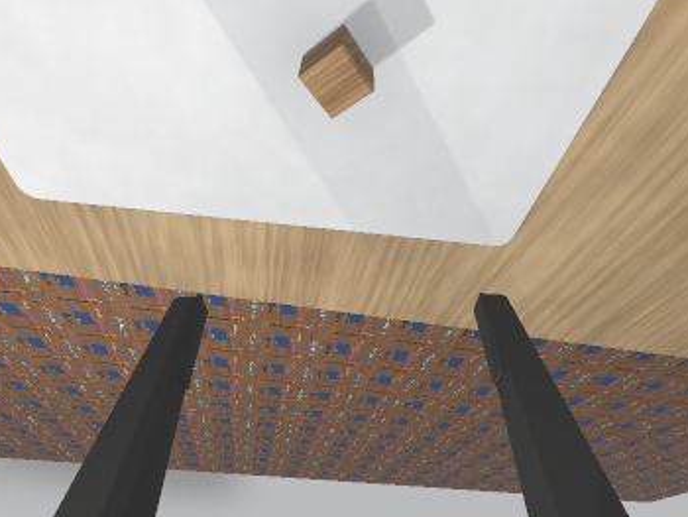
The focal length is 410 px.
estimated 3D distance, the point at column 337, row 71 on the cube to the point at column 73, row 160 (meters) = 0.18
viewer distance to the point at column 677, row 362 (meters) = 2.11
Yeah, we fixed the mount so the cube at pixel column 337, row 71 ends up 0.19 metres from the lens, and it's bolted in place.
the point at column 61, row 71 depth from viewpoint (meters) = 0.22
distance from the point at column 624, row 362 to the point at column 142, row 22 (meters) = 2.59
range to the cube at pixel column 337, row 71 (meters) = 0.19
